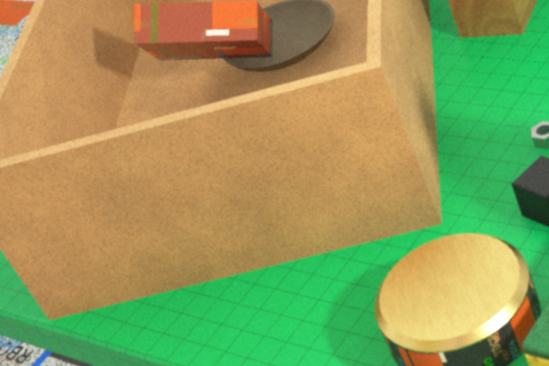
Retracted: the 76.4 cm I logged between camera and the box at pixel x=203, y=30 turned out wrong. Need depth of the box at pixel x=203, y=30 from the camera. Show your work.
Physical size ≈ 10.0 cm
Endpoints: (133, 32), (271, 28)
Apparent size = √((271 − 133)² + (32 − 28)²) = 138 px
Focal length ≈ 1210 px
Distance = focal length × physical size / apparent size = 1210 × 10.0 / 138 = 87.7 cm
